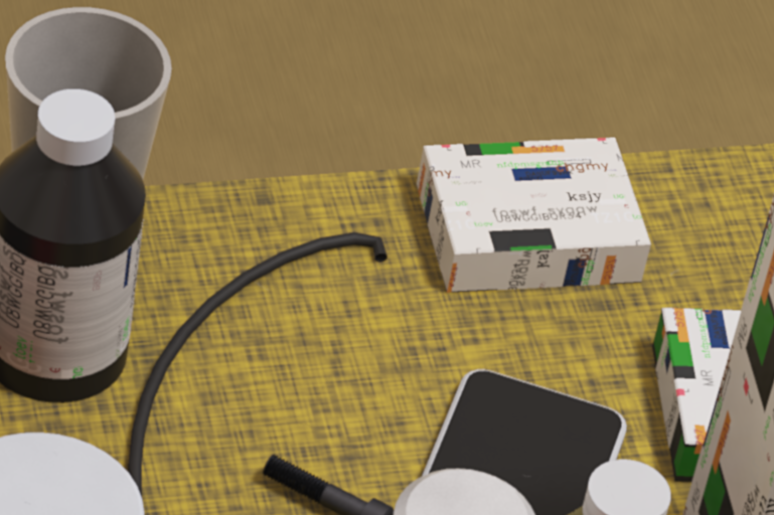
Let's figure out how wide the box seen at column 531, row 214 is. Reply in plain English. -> Close to 0.09 meters.
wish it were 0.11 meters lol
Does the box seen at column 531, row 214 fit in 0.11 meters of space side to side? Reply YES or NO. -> YES
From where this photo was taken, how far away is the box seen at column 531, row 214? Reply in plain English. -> Roughly 1.64 meters from the viewpoint.
